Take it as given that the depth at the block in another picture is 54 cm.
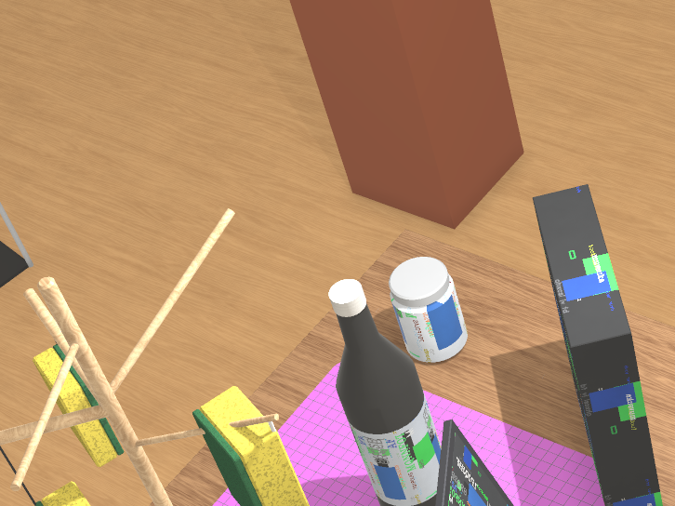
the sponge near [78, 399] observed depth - 141 cm.
